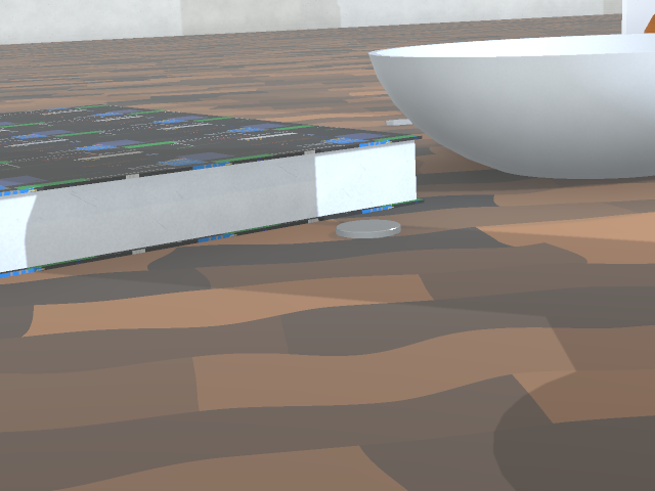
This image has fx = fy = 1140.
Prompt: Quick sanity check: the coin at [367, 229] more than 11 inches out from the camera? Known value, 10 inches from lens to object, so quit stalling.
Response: Nope

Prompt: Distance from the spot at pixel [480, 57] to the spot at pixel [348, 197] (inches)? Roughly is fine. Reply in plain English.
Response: 2 inches

